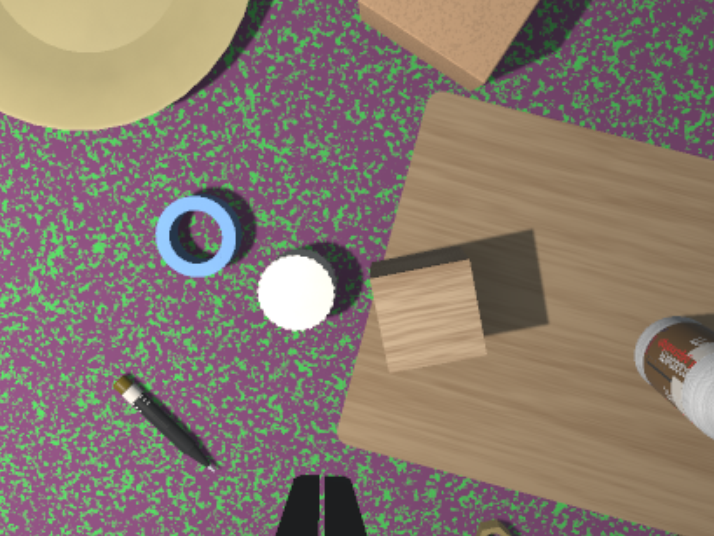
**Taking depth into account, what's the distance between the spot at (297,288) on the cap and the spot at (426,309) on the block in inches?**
~3.1 in

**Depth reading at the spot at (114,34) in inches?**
~16.7 in

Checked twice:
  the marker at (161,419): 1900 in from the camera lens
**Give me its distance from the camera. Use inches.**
It looks closer to 18 in, so I'd double-check that 1900 in.

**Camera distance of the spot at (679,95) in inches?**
~16.7 in

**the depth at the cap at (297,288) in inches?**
~16.7 in

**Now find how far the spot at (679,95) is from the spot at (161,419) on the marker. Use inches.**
~14.4 in

